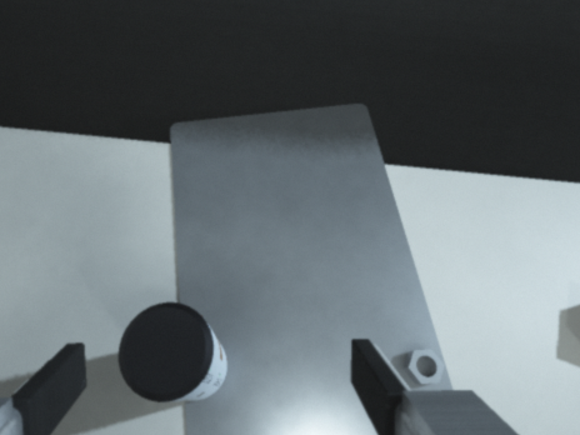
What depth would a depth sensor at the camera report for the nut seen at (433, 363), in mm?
349 mm
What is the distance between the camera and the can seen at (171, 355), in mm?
214 mm
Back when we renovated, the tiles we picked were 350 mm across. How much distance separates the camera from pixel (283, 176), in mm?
419 mm
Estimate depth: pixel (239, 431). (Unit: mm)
321 mm
